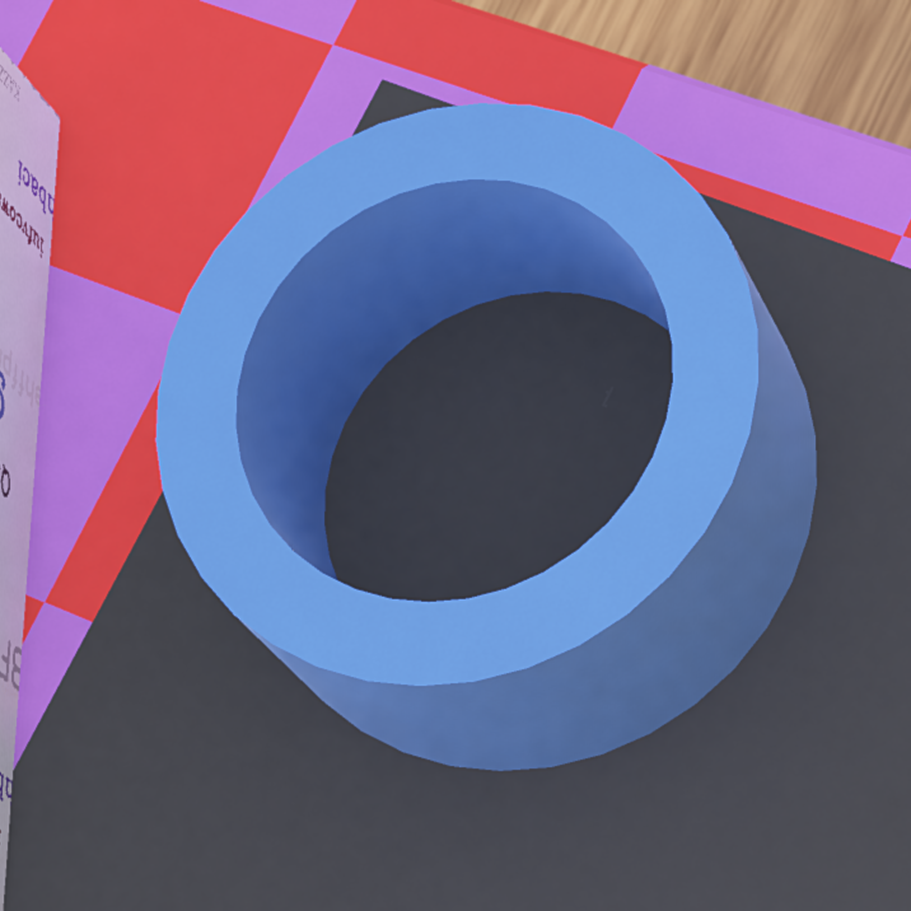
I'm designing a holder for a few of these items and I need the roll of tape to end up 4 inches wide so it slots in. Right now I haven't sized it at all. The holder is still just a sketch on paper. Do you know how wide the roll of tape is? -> Approximately 5 inches.
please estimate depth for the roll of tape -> Roughly 27 inches from the viewpoint.
